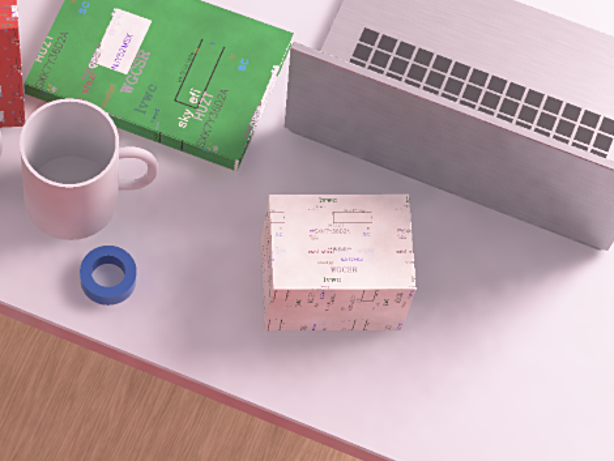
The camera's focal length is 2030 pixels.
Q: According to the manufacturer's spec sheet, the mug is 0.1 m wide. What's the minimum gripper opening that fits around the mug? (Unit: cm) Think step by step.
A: Real size = 10.0 cm (your figure)
No estimate is needed, so the answer is 10.0 cm.
